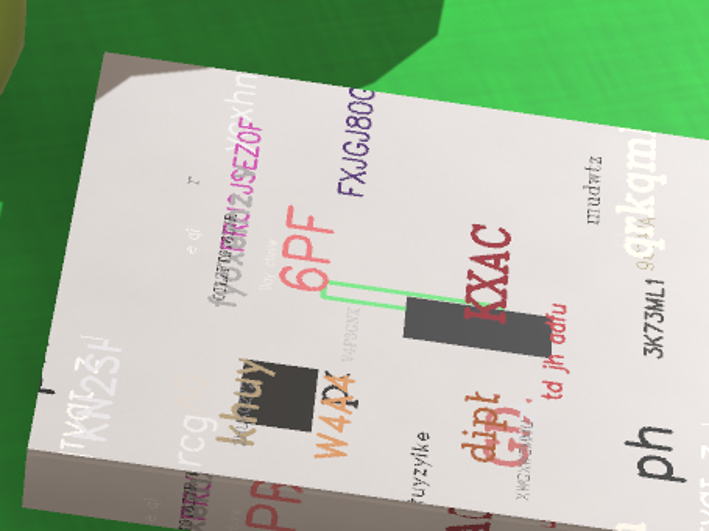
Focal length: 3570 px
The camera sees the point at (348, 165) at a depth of 34.7 inches.
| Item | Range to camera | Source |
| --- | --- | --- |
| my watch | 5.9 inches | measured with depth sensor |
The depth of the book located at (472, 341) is 33.2 inches.
